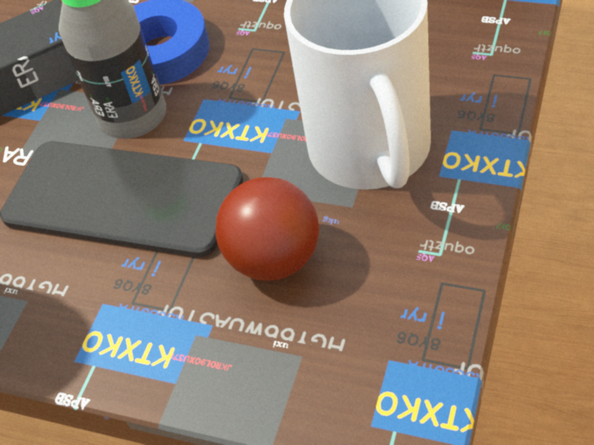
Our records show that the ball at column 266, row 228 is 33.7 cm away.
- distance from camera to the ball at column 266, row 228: 33.7 cm
